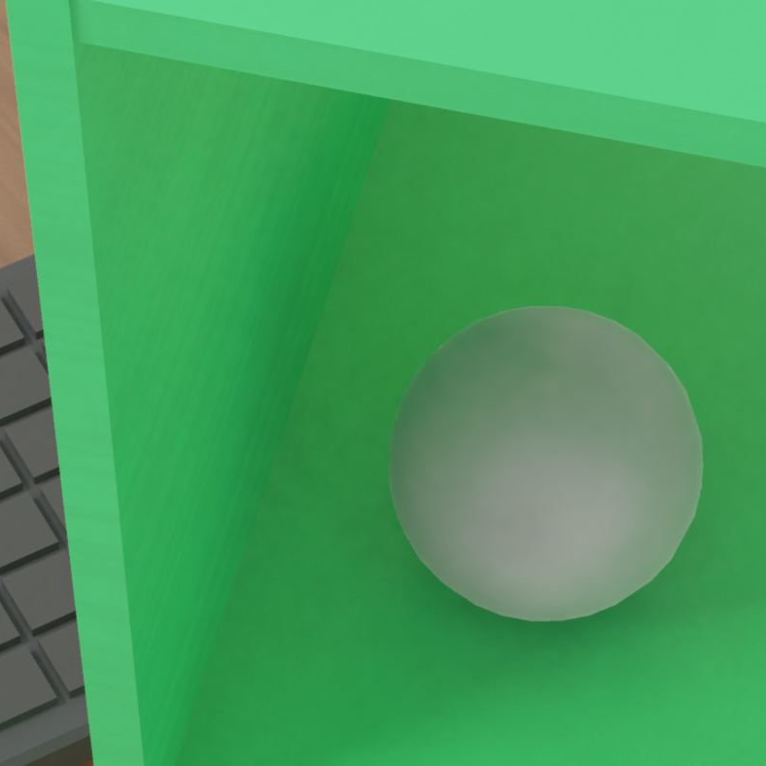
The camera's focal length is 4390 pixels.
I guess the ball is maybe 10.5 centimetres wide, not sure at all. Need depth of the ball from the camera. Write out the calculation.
Physical size: about 4.2 cm
Edge pixels: (389, 463), (702, 463)
Apparent size = 702 - 389 = 313 px
Distance = focal length * physical size / apparent size = 4390 * 4.2 / 313 = 58.9 cm
